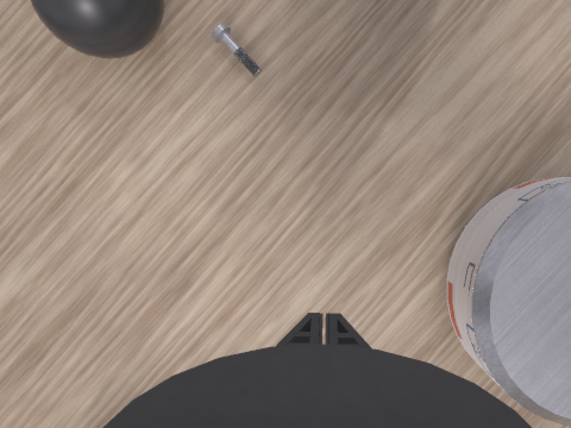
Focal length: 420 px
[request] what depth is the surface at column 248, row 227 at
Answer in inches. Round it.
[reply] 7 inches.
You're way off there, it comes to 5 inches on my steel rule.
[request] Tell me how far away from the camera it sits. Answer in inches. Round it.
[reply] 5 inches.
